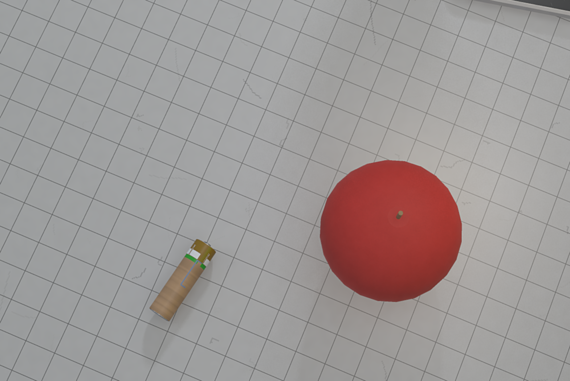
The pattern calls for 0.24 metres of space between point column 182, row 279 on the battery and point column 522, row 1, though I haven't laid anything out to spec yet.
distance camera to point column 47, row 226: 0.656 metres.
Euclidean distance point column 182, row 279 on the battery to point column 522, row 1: 0.278 metres.
